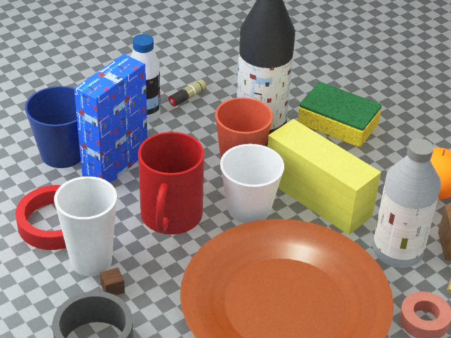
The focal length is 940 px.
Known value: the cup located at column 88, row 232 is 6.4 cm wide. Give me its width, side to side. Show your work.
Actual size ≈ 6.4 cm, as given
Answer: 6.4 cm
